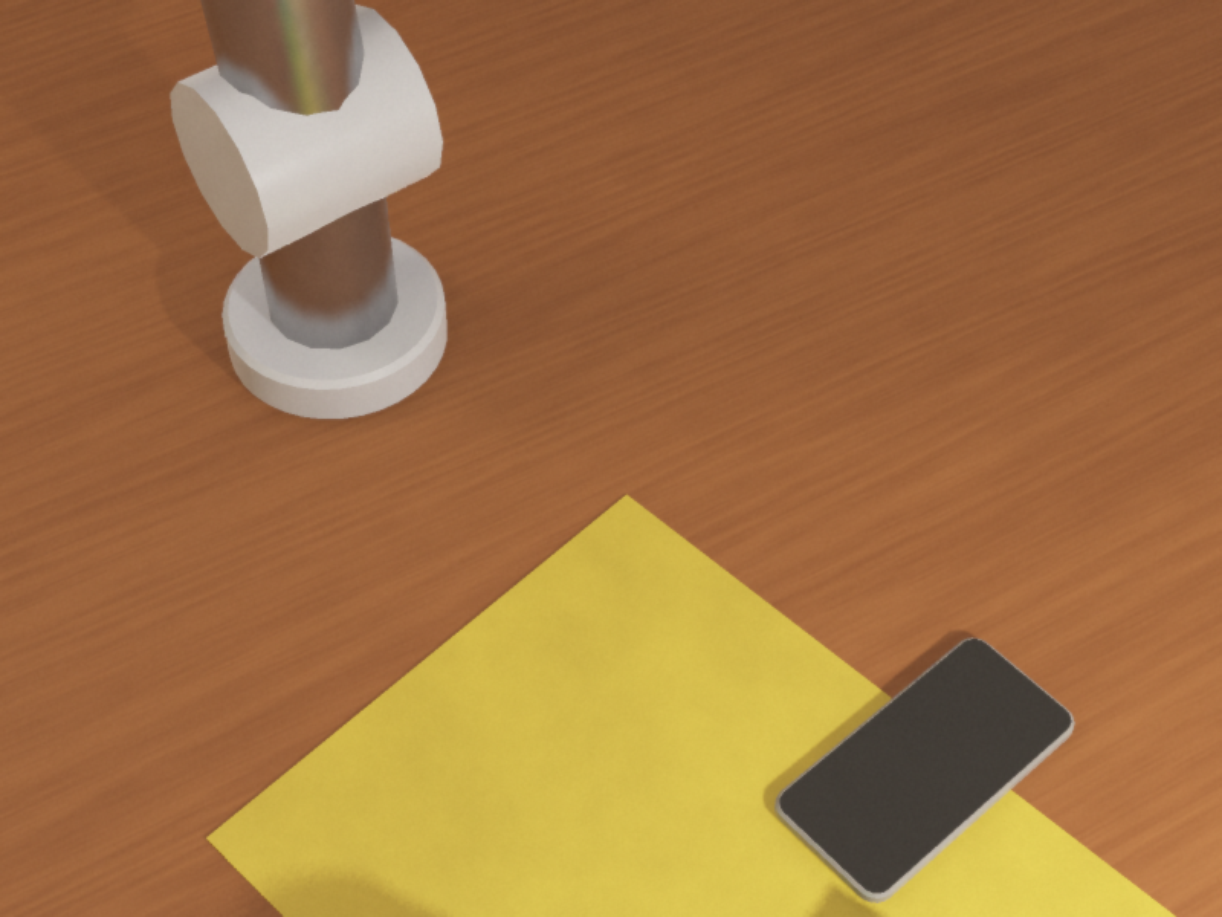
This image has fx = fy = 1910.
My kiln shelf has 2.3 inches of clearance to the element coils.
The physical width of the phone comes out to 3 inches.
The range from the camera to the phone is 39.2 inches.
